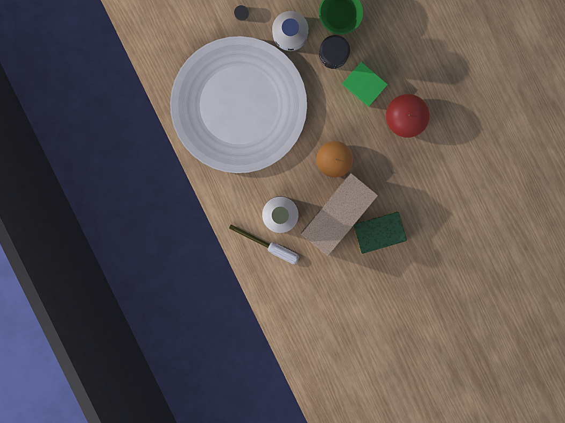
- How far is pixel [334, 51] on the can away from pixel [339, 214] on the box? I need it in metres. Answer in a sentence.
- A string stretched from pixel [334, 51] on the can to pixel [339, 214] on the box would measure 0.29 metres.
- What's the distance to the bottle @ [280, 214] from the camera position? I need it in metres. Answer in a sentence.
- Relative to the camera, the bottle @ [280, 214] sits at a depth of 3.61 metres.
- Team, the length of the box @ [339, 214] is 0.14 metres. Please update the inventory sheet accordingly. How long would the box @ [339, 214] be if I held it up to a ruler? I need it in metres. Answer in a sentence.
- Along its longest axis, the box @ [339, 214] measures 0.14 metres.
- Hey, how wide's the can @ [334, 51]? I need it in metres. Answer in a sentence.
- The width of the can @ [334, 51] is 0.05 metres.
